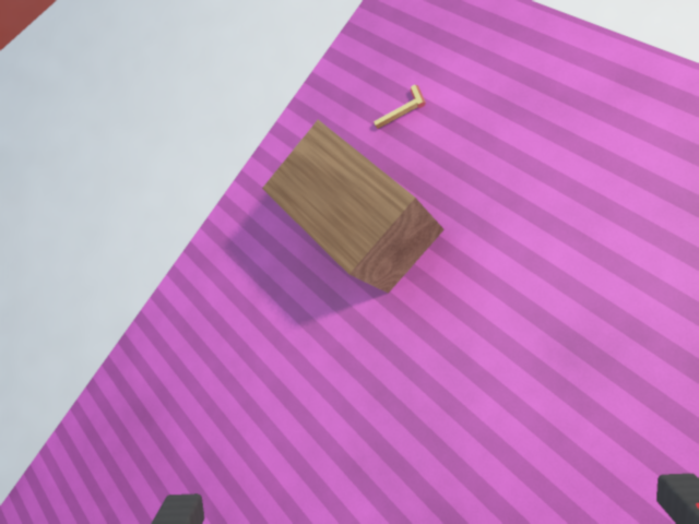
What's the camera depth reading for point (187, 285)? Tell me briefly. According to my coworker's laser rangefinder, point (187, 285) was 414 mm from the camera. The scene depth at point (187, 285) is 414 mm.
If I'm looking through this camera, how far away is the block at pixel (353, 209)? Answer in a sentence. The scene depth at the block at pixel (353, 209) is 291 mm.
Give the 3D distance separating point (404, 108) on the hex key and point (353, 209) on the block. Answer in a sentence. Measured in 3D, the distance from point (404, 108) on the hex key to point (353, 209) on the block is 110 mm.
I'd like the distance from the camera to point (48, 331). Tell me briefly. The camera sees point (48, 331) at a depth of 476 mm.
